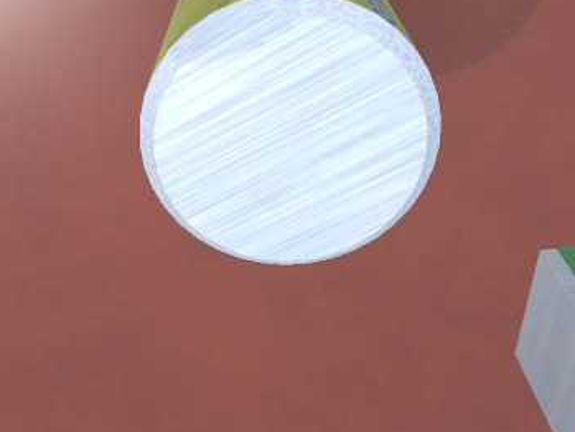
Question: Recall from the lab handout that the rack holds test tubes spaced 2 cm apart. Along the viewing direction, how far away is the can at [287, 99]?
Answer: approximately 16 cm

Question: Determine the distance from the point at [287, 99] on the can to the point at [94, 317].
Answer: approximately 21 cm

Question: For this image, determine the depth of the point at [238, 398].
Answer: approximately 37 cm

